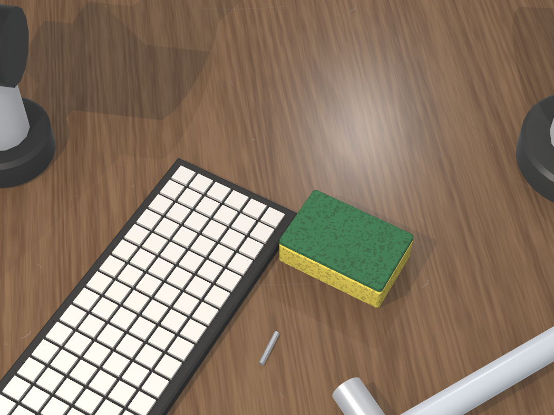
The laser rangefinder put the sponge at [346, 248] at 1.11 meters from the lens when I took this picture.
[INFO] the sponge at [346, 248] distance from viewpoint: 1.11 meters
